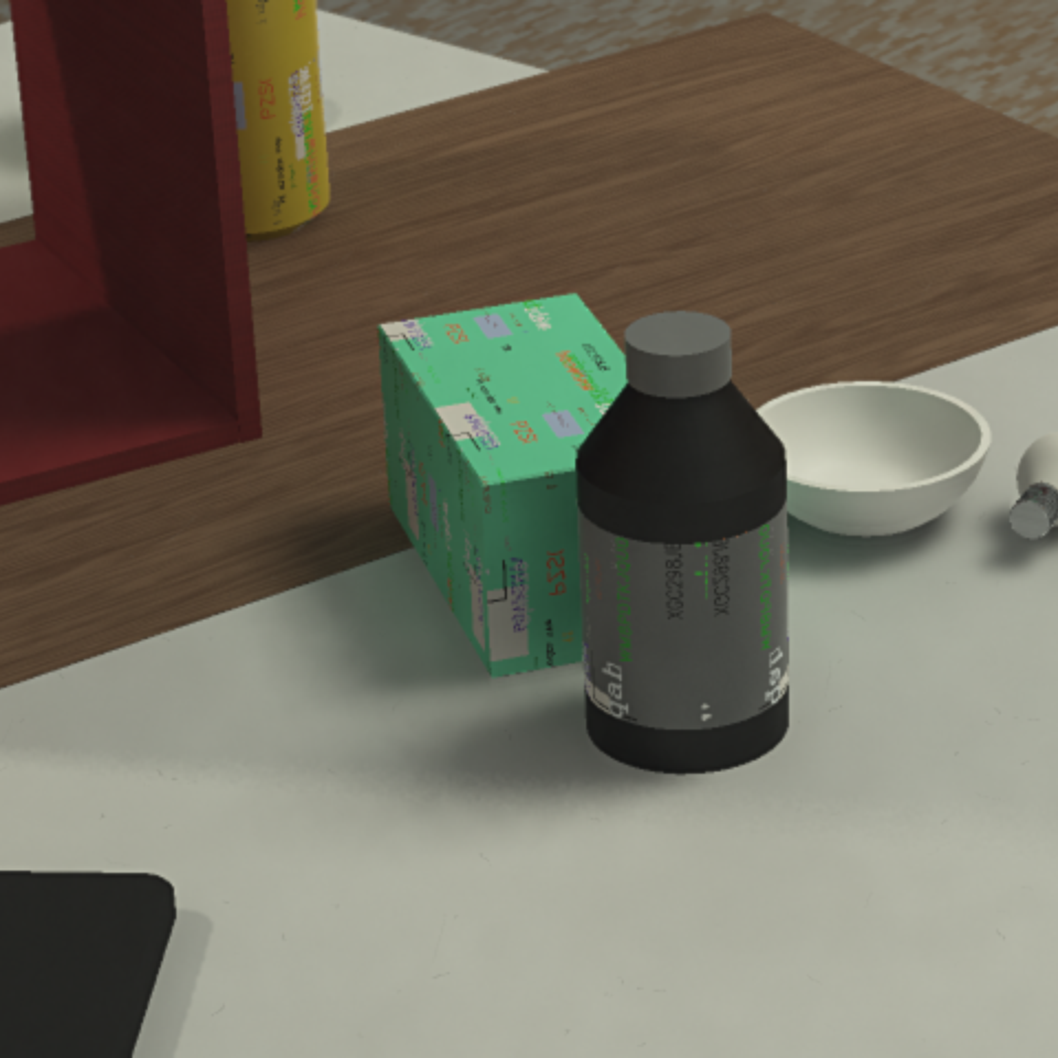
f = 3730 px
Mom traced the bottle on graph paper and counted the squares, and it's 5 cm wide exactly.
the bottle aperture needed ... 5 cm.
